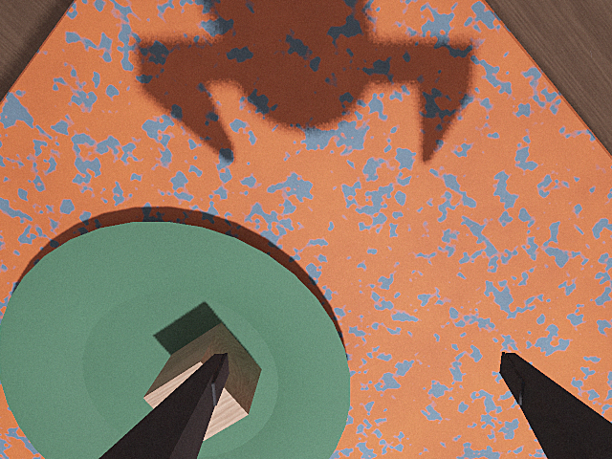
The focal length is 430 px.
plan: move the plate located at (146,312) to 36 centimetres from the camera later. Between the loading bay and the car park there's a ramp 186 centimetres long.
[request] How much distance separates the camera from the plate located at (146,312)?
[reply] 30 centimetres
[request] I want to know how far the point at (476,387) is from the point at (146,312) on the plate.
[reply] 24 centimetres
